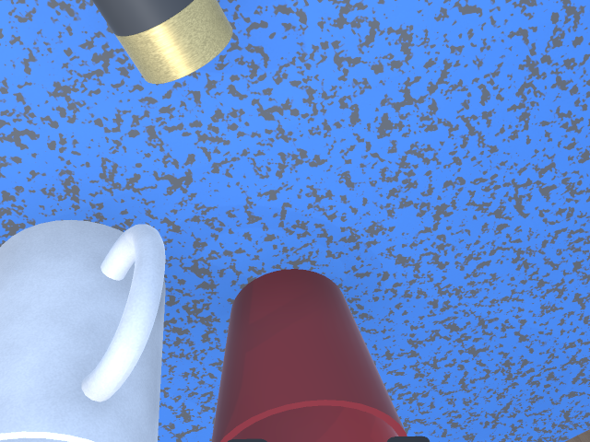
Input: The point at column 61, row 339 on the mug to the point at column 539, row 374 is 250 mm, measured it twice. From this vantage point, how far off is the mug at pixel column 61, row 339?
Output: Around 237 mm.
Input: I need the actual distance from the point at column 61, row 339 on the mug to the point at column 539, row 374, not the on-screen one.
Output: 250 mm.
